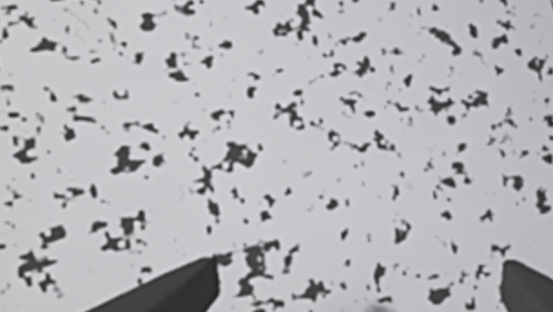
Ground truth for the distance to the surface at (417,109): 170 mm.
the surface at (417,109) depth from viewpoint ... 170 mm.
